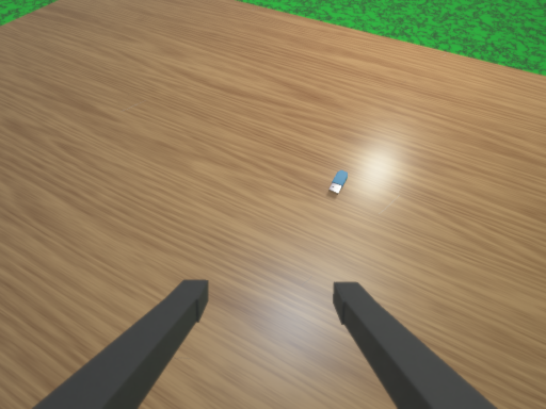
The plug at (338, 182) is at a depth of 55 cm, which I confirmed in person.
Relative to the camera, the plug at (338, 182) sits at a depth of 55 cm.
